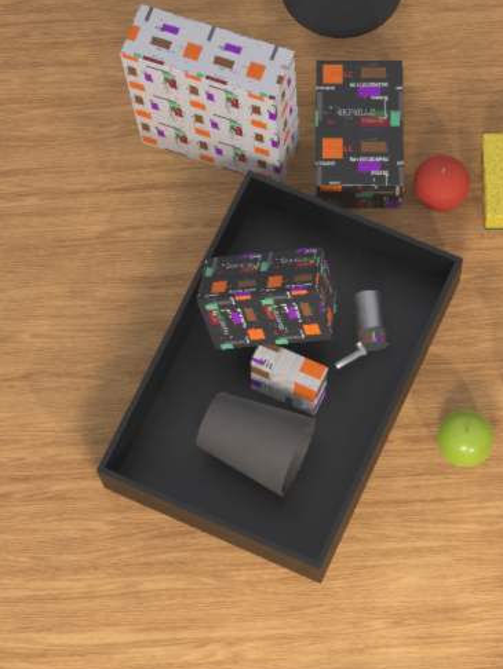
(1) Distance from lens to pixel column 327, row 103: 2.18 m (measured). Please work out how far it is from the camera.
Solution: That's 2.18 m.
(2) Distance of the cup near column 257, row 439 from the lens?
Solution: It's 2.04 m away.
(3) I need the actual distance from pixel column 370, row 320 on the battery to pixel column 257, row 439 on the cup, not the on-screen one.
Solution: It comes to 0.2 m.
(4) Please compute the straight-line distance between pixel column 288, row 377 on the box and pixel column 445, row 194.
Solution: I get 0.28 m.
